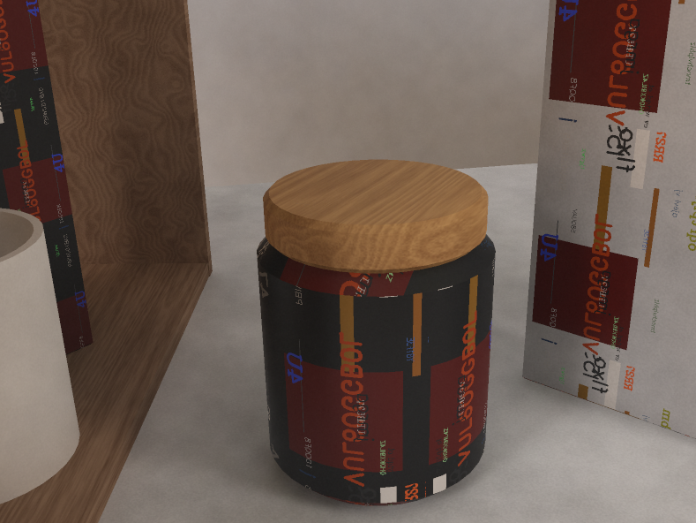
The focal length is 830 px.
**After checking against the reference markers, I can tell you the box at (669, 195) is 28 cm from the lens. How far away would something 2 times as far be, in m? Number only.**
0.56

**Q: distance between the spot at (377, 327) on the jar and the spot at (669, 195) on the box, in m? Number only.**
0.115

